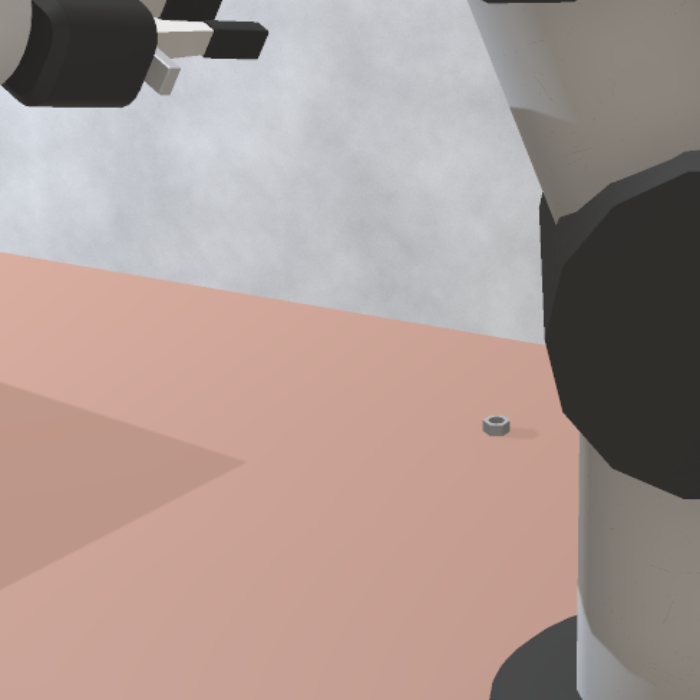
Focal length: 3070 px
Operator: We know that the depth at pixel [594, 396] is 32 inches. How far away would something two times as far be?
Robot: 64 inches
